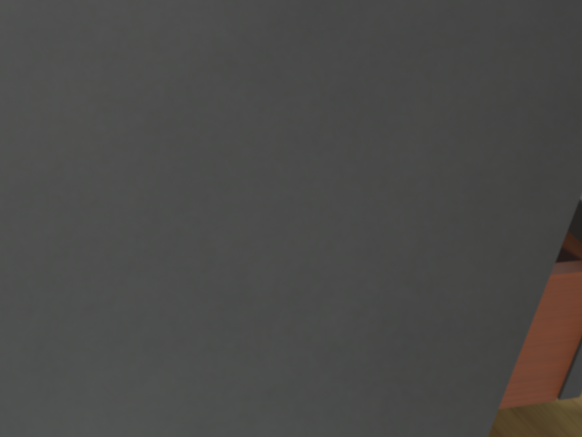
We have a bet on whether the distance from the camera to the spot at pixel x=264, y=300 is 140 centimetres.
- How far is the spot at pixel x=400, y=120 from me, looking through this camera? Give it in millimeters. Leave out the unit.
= 761
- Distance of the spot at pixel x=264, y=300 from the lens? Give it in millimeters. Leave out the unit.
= 779
